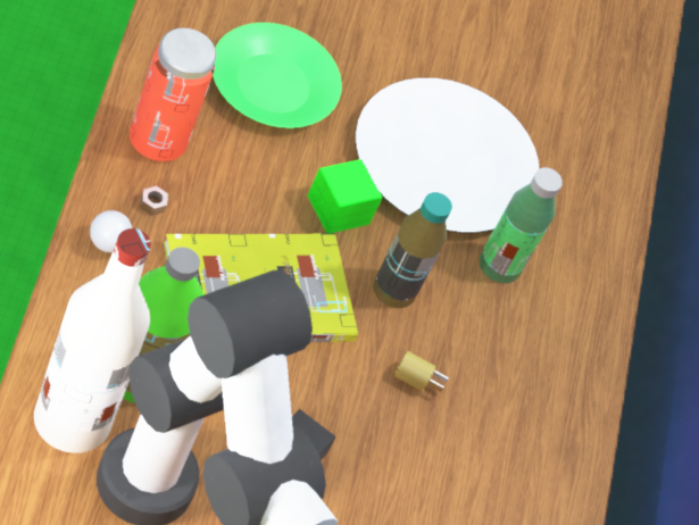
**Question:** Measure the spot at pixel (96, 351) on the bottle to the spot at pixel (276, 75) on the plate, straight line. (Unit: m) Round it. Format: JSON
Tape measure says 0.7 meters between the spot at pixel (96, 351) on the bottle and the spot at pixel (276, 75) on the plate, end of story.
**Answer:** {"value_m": 0.7}

